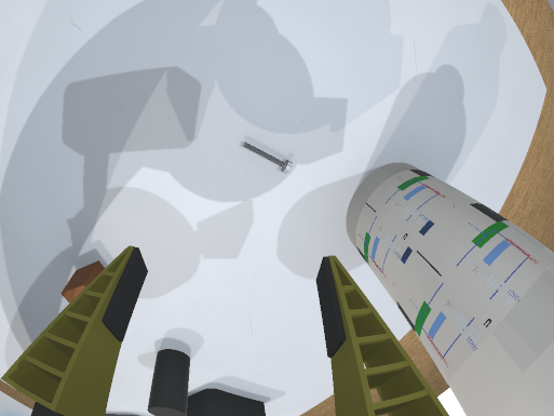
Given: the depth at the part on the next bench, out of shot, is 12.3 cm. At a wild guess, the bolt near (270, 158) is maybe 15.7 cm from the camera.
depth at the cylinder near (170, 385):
15.8 cm
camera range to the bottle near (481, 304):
6.1 cm
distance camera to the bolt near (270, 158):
12.9 cm
